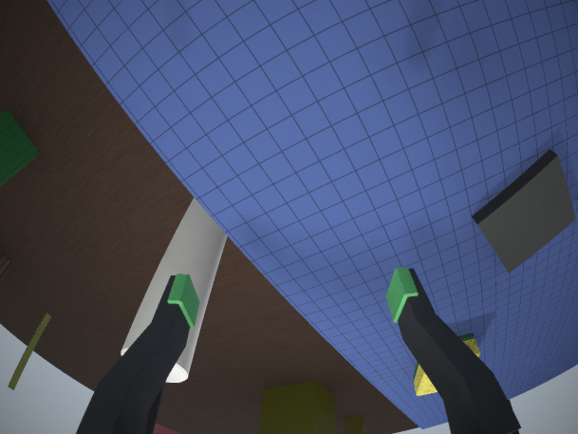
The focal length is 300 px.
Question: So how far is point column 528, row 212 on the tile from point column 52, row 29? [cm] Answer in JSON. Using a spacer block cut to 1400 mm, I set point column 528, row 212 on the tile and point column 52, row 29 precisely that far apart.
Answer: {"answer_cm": 140}

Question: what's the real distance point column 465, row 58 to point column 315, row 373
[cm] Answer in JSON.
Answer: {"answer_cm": 230.9}

